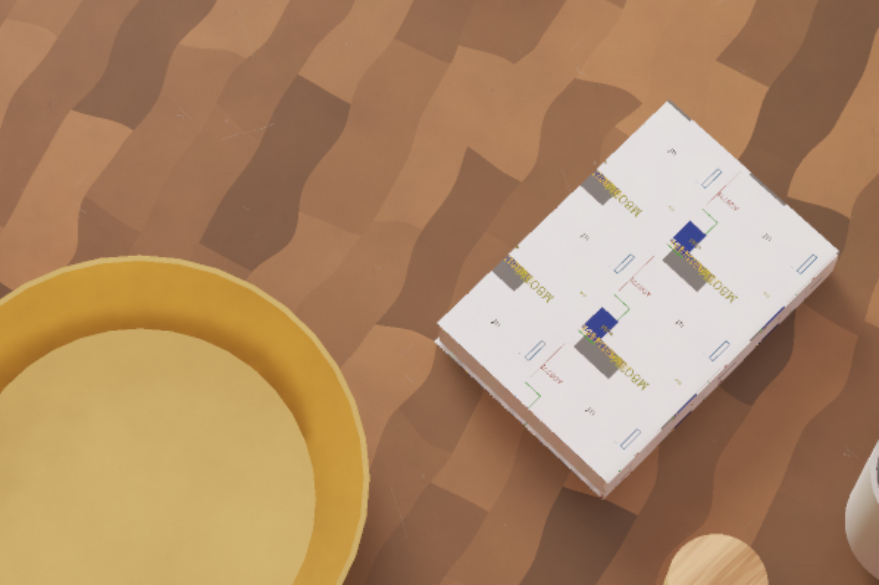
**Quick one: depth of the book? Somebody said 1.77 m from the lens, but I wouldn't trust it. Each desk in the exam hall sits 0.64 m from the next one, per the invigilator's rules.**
2.09 m

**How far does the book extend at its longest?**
0.18 m

